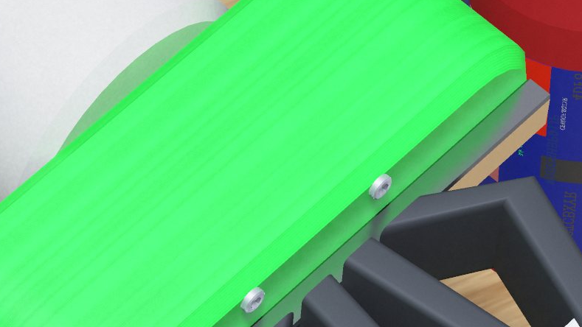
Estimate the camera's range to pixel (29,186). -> About 772 mm.
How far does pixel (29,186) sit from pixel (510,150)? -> roughly 96 mm
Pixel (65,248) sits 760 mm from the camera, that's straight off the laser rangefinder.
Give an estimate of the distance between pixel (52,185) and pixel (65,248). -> I get 14 mm.
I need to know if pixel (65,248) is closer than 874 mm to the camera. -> Yes.
